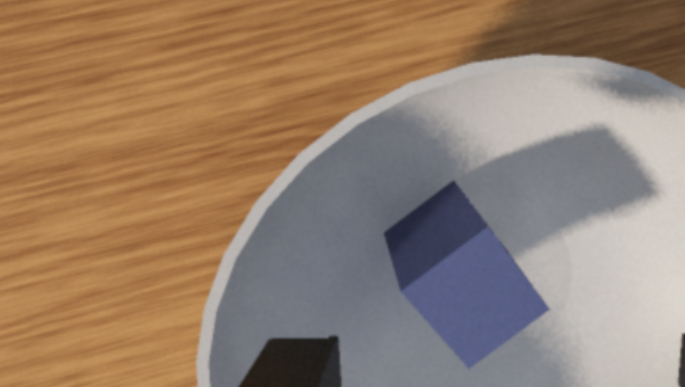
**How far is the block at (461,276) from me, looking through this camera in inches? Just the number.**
6.9

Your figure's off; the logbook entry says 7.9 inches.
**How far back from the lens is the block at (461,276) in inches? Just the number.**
7.9

